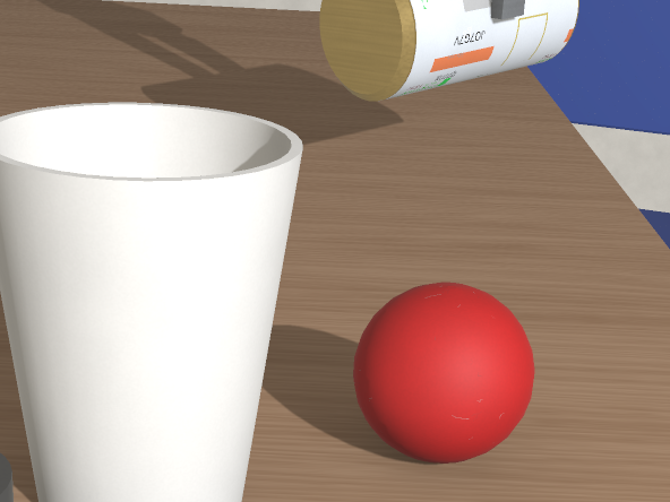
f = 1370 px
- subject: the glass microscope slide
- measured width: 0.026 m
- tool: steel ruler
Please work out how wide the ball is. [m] 0.055 m
